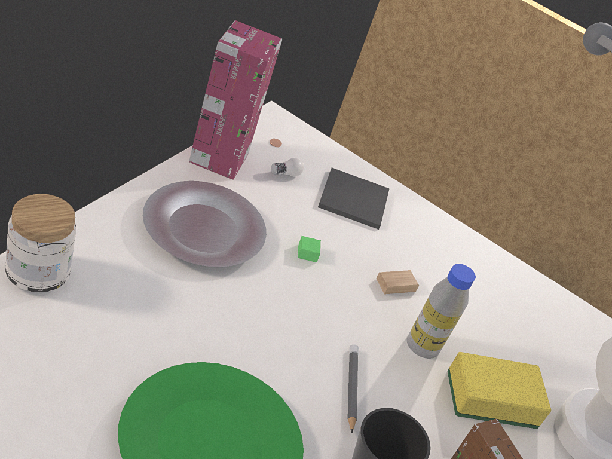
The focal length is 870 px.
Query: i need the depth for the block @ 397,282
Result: 114.9 cm
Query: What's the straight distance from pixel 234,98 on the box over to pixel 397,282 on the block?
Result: 32.4 cm
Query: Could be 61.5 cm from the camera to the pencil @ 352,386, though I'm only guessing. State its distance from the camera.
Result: 100.1 cm
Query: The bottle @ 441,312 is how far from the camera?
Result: 103.1 cm
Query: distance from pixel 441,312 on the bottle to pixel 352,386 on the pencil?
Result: 13.7 cm
